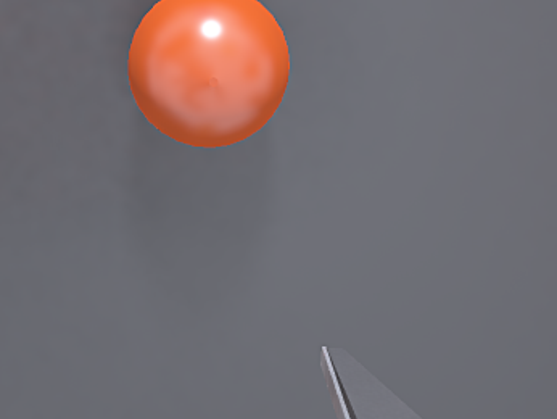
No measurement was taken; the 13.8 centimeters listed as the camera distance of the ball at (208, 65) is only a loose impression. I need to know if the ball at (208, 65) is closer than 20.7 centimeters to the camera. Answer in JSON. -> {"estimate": true}
